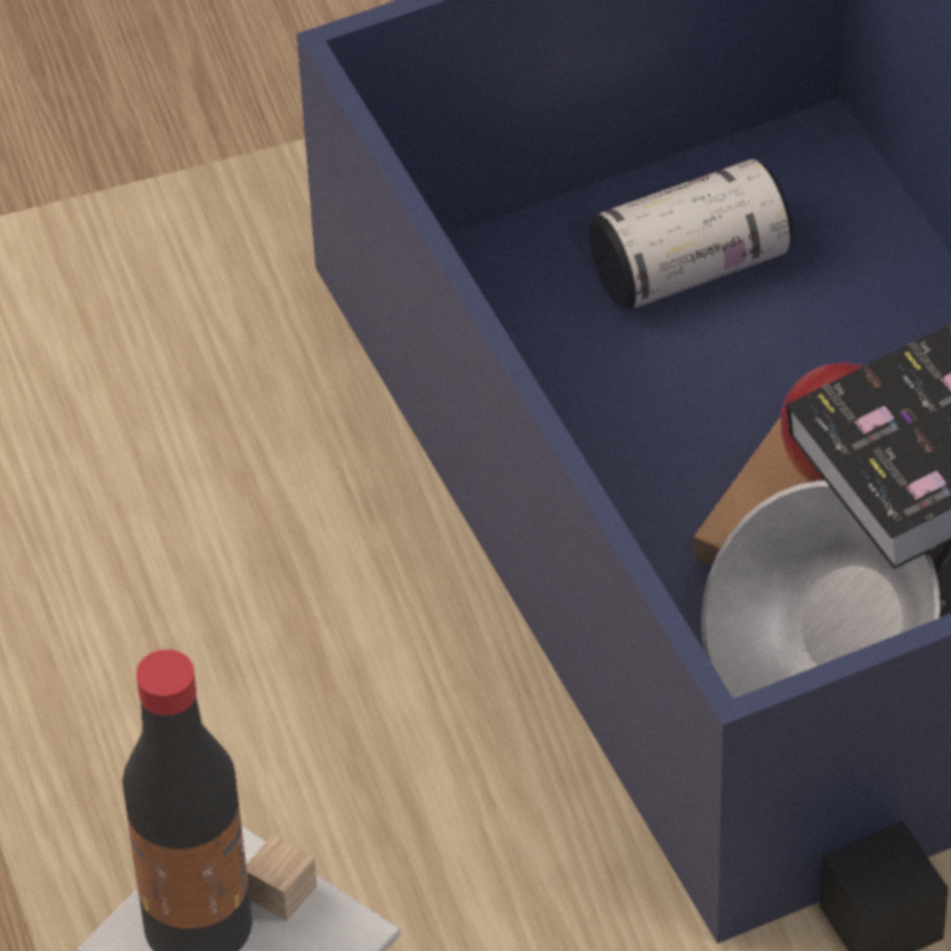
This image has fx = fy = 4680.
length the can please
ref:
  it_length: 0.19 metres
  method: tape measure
0.19 metres.
